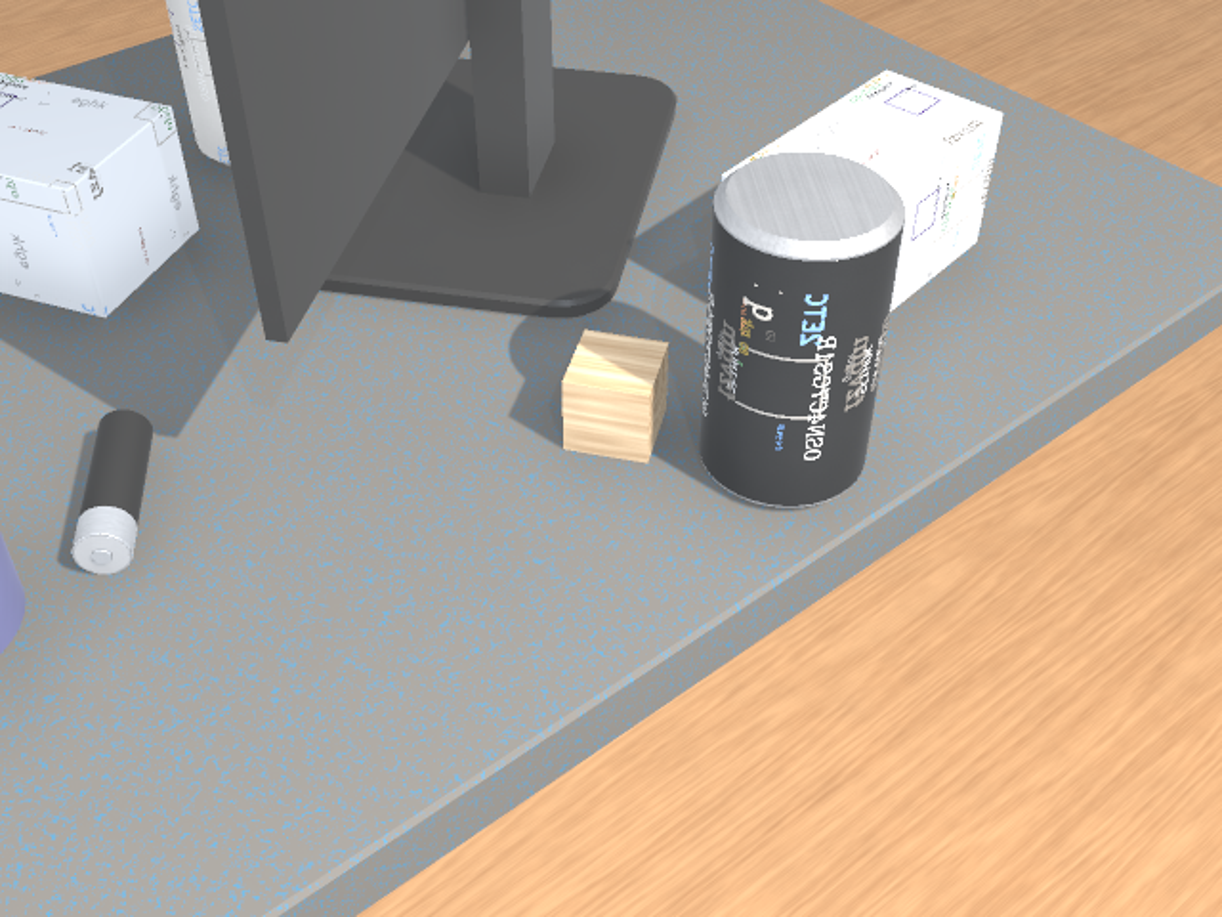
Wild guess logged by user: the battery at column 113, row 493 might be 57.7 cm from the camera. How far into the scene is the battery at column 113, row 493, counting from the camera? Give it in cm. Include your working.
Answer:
Actual size ~ 2.0 cm
Endpoints: (86, 487), (141, 496)
Apparent size = sqrt((141 - 86)**2 + (496 - 487)**2) = 56 px
Focal length ~ 1430 px
Distance = focal length * actual size / apparent size = 1430 * 2.0 / 56 = 51.1 cm
